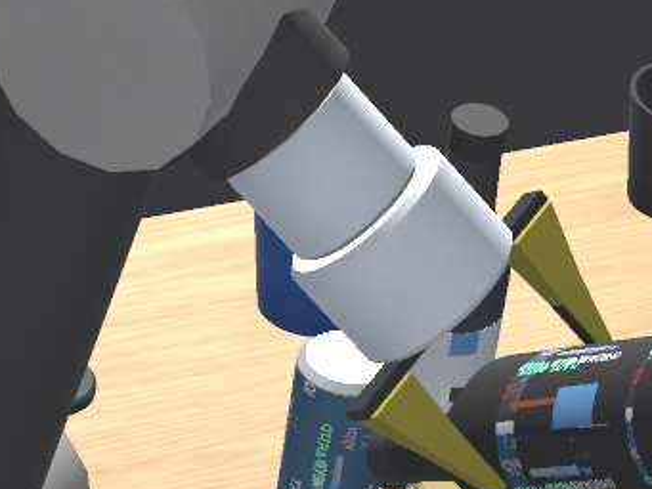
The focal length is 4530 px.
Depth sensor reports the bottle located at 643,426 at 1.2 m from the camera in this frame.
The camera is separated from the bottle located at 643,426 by 1.2 m.
